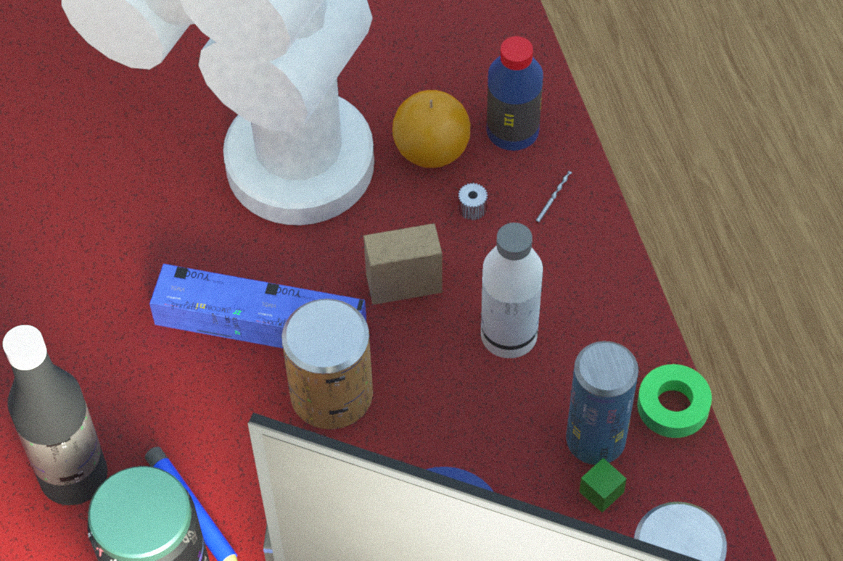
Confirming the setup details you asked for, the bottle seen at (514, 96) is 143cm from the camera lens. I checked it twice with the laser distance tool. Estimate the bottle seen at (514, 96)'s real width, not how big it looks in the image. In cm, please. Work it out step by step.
Distance from the camera = 143.0 cm, as given
Edges: (487, 92), (541, 94)
Size in pixels = √((541 − 487)² + (94 − 92)²) = 54 px
Focal length ≈ 1870 px
Physical size = distance from the camera × size in pixels / focal length = 143.0 × 54 / 1870 = 4.1 cm
